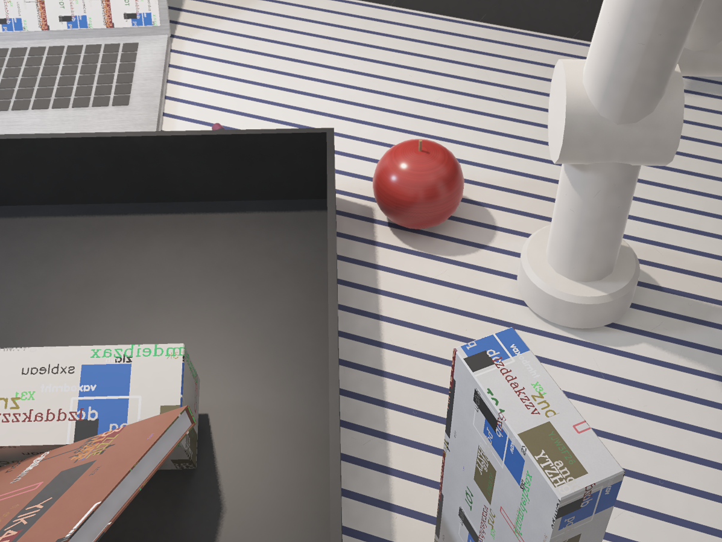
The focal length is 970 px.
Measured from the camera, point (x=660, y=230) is 825 millimeters away.
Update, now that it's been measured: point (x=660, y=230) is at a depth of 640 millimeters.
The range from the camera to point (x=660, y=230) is 640 millimeters.
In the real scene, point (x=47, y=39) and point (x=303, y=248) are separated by 323 millimeters, point to point.
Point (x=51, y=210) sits 652 millimeters from the camera.
